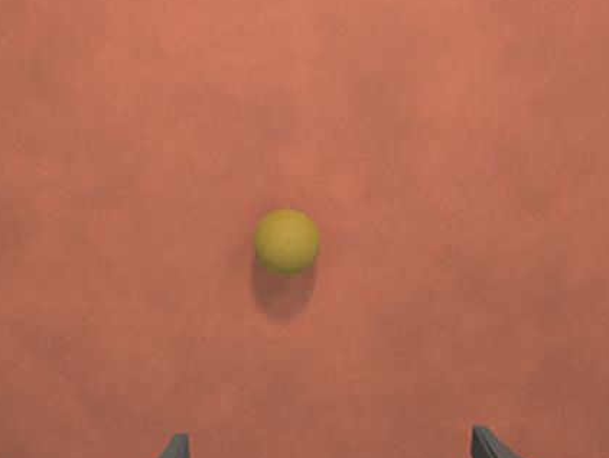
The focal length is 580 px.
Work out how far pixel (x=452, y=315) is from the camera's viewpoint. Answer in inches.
Roughly 14.6 in

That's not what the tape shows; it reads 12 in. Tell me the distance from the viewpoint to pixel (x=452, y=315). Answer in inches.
12 in

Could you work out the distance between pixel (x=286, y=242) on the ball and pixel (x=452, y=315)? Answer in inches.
Roughly 4.1 in

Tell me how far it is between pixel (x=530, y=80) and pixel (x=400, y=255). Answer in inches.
Roughly 4 in

